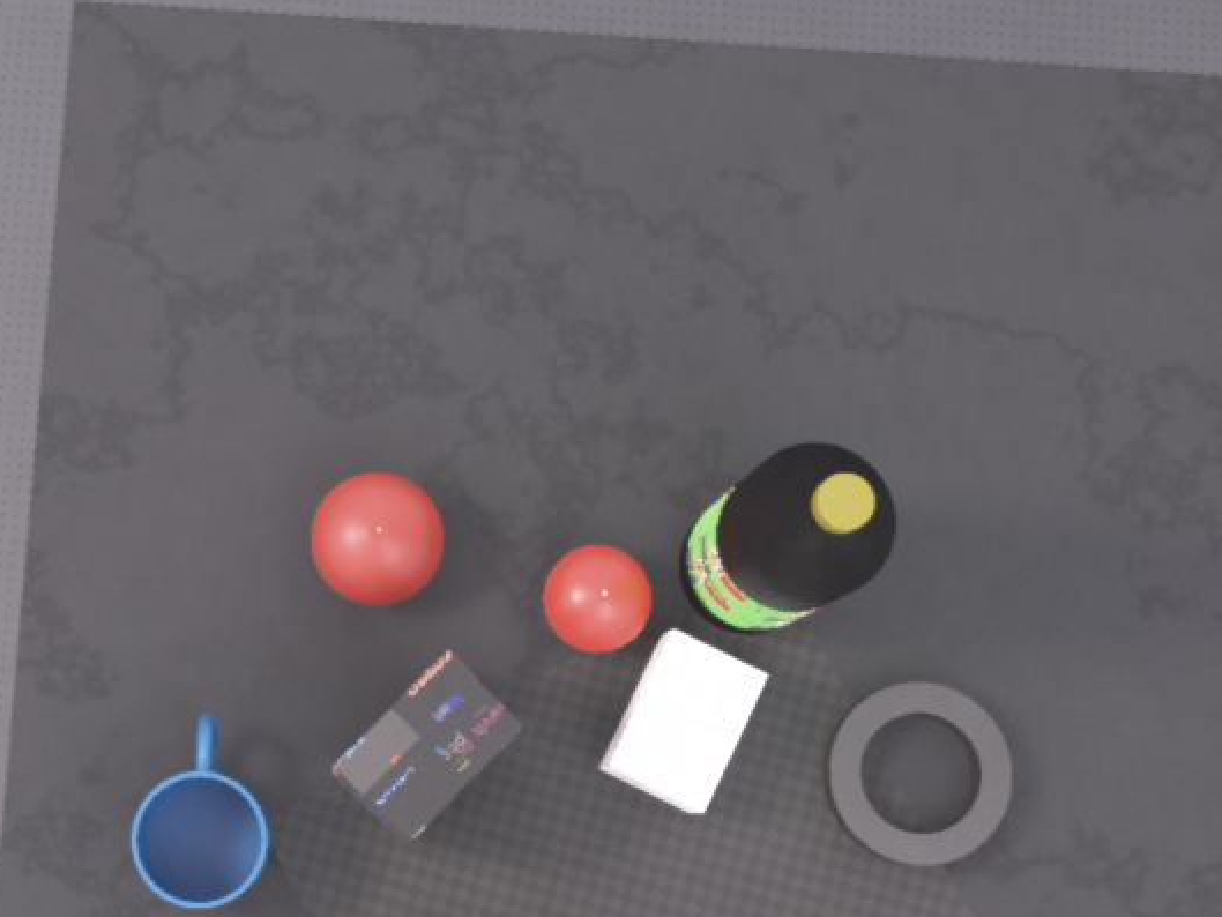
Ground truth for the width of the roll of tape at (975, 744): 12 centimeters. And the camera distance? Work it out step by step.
Actual span = 12.0 cm (given)
Opposite edges: (823, 773), (1010, 773)
Apparent span = 1010 - 823 = 187 px
Focal length ≈ 2520 px
Depth = focal length · actual span / apparent span = 2520 · 12.0 / 187 = 161.7 cm
